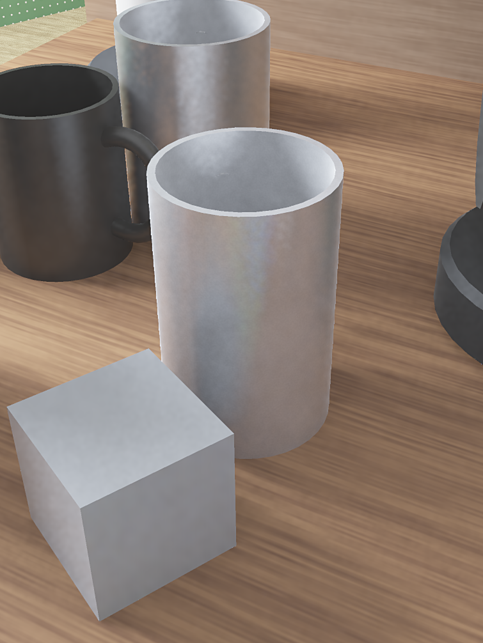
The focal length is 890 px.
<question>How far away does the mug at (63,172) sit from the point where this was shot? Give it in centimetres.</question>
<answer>approx. 43.2 cm</answer>
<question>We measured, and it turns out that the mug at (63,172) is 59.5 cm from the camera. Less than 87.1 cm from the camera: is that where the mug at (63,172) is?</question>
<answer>yes</answer>
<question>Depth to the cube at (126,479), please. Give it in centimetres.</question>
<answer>approx. 38.1 cm</answer>
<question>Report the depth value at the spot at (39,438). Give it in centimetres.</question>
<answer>approx. 40.2 cm</answer>
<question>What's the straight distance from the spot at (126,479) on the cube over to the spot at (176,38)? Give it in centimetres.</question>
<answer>approx. 41.6 cm</answer>
